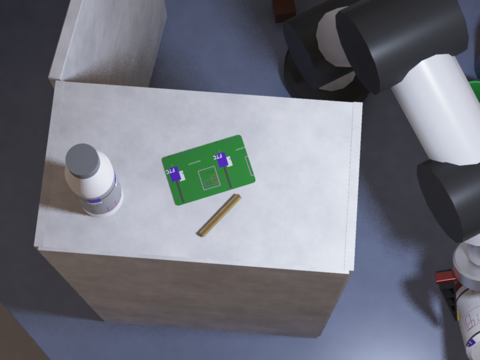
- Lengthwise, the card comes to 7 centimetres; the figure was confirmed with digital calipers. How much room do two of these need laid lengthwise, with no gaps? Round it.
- Going by the figure you gave, it's 14 centimetres.
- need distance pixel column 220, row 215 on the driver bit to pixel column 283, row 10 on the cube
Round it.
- The direct distance between pixel column 220, row 215 on the driver bit and pixel column 283, row 10 on the cube works out to 56 centimetres.
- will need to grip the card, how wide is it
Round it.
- In reality, the card is 4 centimetres wide.
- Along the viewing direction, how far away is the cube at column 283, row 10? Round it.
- The distance between the lens and the cube at column 283, row 10 is 140 centimetres.
